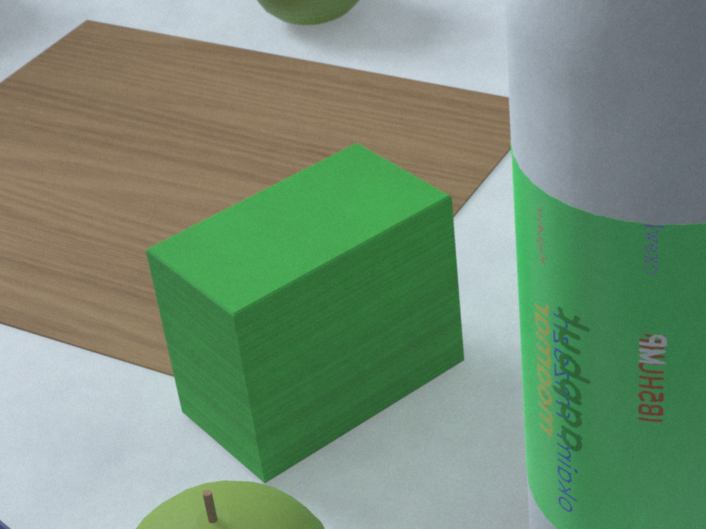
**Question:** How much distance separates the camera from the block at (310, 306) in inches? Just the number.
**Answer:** 18.6

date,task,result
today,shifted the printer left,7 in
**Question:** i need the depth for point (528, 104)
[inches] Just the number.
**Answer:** 13.4

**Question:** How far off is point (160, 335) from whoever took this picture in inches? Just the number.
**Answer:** 22.2

